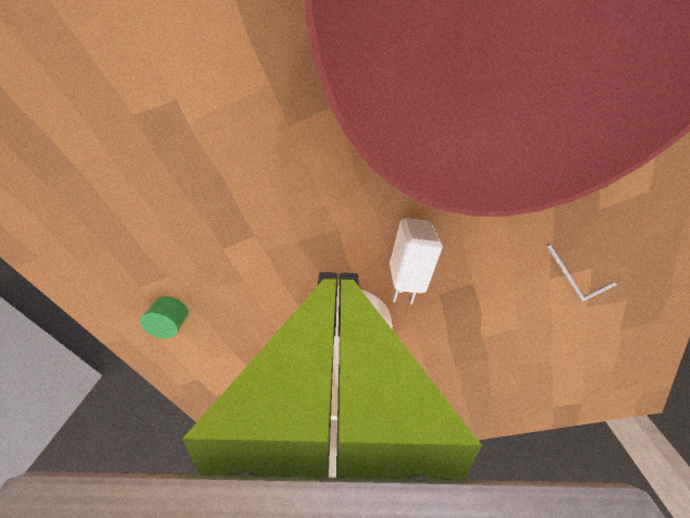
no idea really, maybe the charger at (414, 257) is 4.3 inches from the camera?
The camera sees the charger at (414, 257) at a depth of 7.4 inches.
